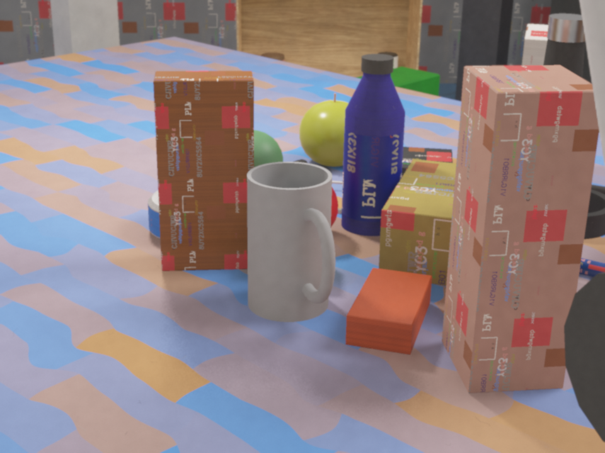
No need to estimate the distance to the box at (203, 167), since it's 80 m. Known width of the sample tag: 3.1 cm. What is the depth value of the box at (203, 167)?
That 80 m doesn't fit this picture. I'd estimate 79.7 cm.
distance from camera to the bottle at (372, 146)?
Depth: 87.8 cm.
